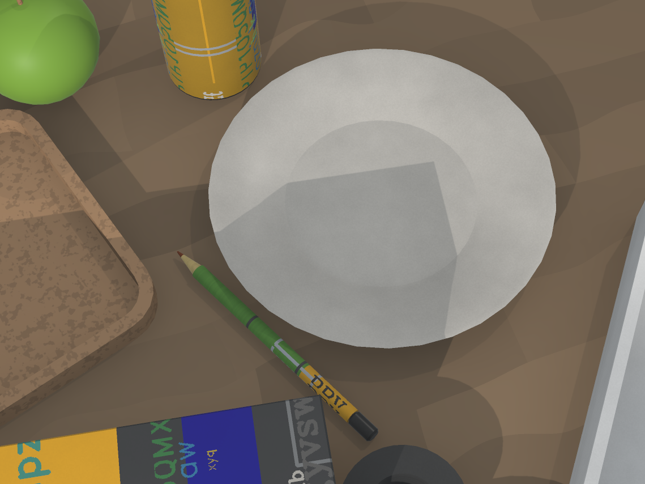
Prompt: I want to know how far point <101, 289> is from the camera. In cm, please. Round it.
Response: around 54 cm

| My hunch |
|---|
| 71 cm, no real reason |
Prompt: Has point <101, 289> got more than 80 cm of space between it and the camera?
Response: no

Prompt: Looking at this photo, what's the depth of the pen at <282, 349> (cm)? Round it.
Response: around 52 cm

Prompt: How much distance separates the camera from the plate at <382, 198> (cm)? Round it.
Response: around 56 cm

